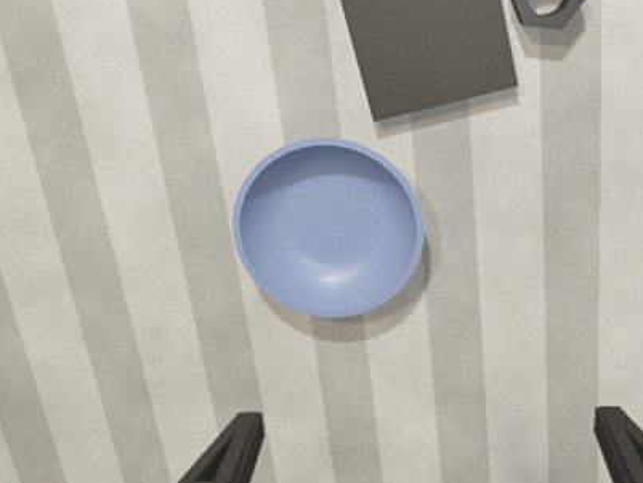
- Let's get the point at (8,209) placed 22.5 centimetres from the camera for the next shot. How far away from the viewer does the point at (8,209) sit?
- The point at (8,209) sits about 32.7 centimetres away.
